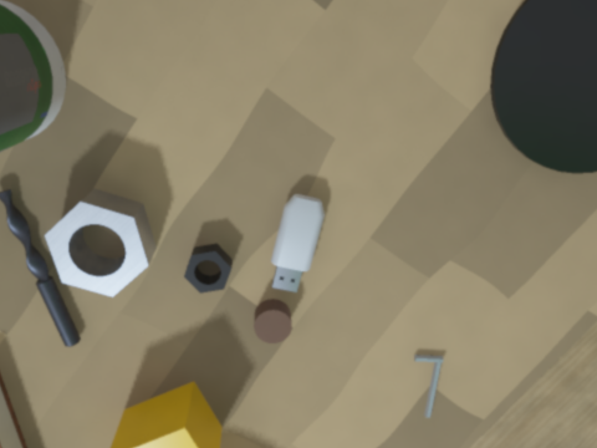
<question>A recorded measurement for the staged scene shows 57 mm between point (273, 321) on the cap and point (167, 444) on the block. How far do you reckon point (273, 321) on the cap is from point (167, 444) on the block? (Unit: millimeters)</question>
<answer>57 mm.</answer>
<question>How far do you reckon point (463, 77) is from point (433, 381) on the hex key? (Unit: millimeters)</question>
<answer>116 mm.</answer>
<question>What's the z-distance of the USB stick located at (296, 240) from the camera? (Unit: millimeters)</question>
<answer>192 mm.</answer>
